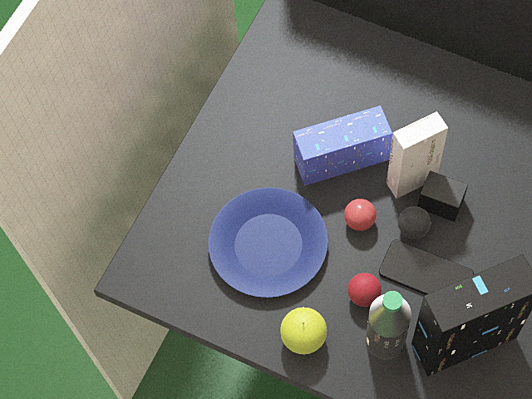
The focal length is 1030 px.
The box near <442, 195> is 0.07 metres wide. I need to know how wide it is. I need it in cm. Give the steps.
True size ≈ 7.0 cm, as given
So the width is 7.0 cm.
